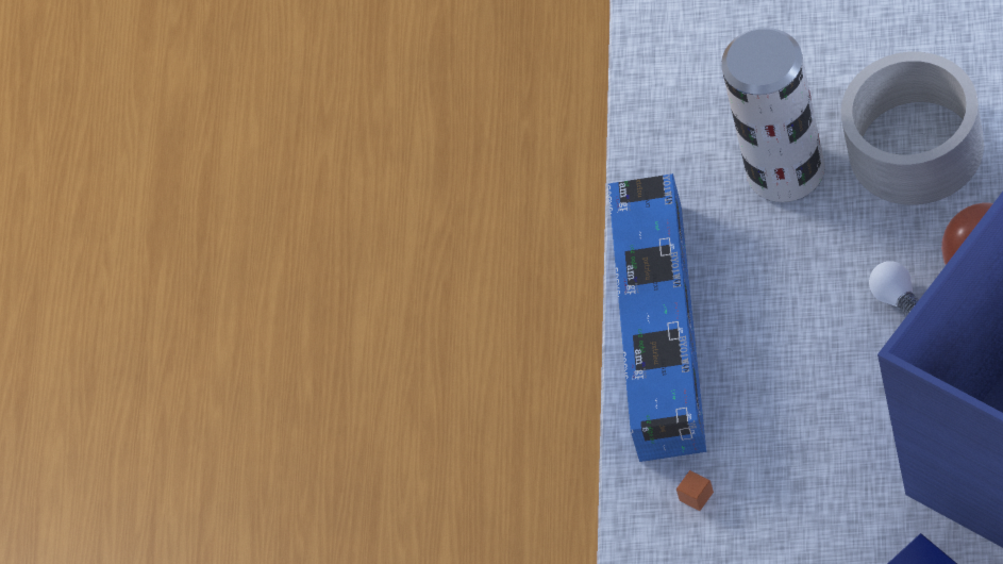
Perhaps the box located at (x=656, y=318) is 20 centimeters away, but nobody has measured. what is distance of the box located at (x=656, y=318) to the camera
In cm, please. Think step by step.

Physical span ≈ 4.7 cm
Opposite edges: (620, 321), (692, 314)
Span in the image = sqrt((692 - 620)^2 + (321 - 314)^2) = 72 px
Focal length ≈ 4460 px
Depth = focal length * physical span / span in the image = 4460 * 4.7 / 72 = 291.1 cm
